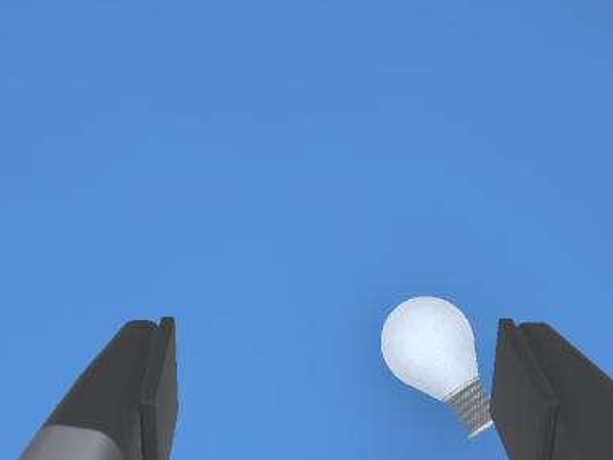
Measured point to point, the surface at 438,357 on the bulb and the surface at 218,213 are 8.2 cm apart.
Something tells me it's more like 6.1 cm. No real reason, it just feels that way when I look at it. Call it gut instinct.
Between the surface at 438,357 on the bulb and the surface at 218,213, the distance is 8.2 cm.
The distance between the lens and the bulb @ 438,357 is 22.1 cm.
